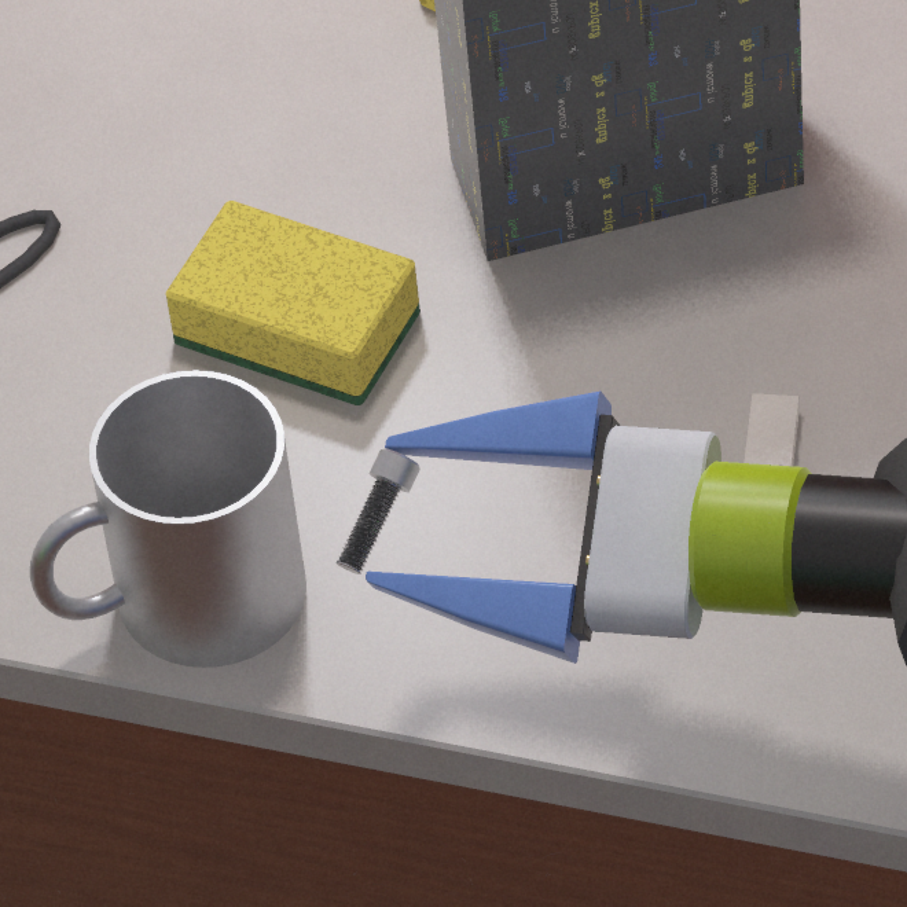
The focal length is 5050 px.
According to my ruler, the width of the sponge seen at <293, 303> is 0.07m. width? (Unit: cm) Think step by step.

Real span = 7.0 cm, as given
There's nothing to calculate: the width is 7.0 cm.
